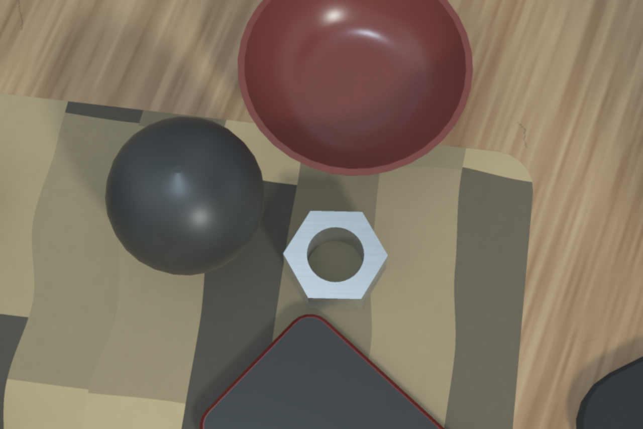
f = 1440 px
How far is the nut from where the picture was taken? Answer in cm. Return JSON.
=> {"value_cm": 61.8}
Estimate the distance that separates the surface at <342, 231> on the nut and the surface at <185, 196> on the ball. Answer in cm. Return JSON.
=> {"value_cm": 8}
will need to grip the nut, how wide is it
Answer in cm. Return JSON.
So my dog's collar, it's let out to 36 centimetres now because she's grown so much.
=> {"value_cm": 4.3}
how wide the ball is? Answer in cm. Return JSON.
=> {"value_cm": 6.5}
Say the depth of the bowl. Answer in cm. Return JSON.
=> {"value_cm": 65.2}
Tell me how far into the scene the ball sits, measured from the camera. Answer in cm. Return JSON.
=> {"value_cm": 57.1}
